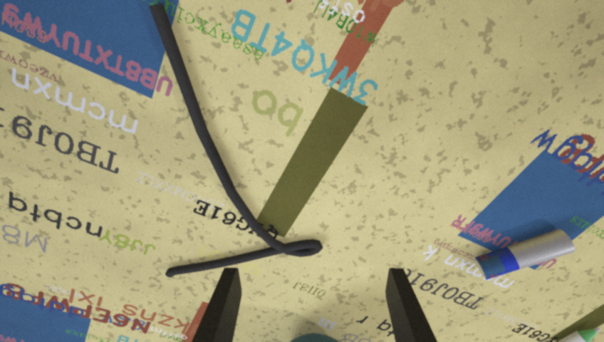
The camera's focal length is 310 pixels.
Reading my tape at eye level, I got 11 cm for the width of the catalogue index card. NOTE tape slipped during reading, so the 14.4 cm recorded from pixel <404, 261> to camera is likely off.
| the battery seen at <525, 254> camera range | 18.2 cm |
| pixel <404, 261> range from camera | 20.1 cm |
